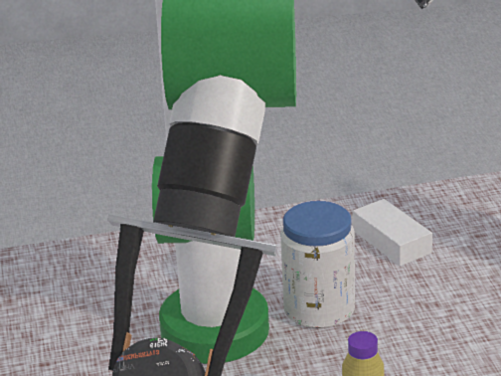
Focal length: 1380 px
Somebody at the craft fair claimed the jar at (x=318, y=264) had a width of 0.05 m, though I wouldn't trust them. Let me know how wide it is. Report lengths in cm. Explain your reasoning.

Distance: about 154.9 cm
Edge pixels: (282, 264), (354, 264)
Size in pixels = 354 - 282 = 72 px
Actual size = distance * size in pixels / focal length = 154.9 * 72 / 1380 = 8.1 cm
